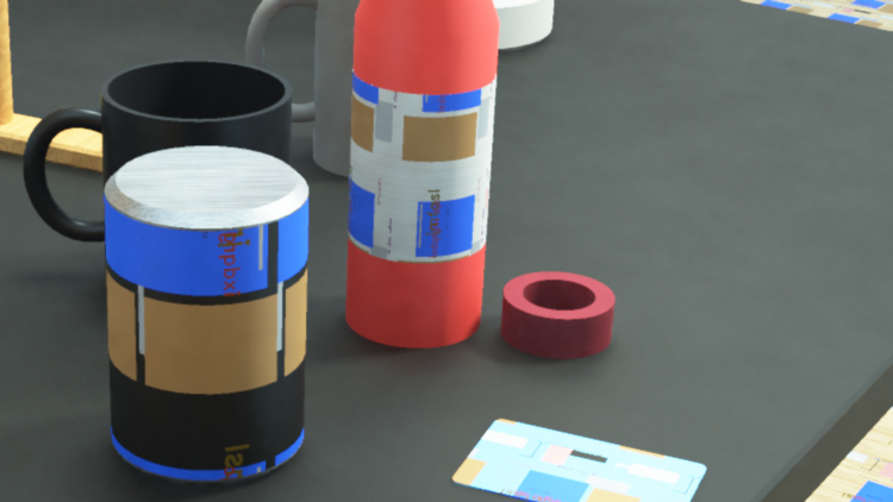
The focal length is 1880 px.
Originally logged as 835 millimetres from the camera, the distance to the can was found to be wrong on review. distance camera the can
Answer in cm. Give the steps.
Actual size ~ 12.7 cm
Opposite edges: (206, 146), (206, 485)
Size in pixels = 485 - 146 = 339 px
Distance from the camera = focal length * actual size / size in pixels = 1880 * 12.7 / 339 = 70.4 cm
